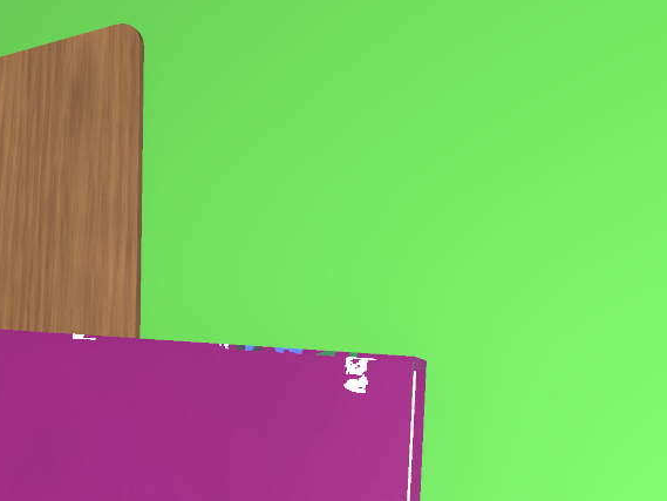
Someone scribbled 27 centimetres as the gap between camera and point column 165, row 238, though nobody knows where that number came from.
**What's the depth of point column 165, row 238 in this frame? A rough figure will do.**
15 centimetres

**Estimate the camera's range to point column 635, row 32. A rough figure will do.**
13 centimetres

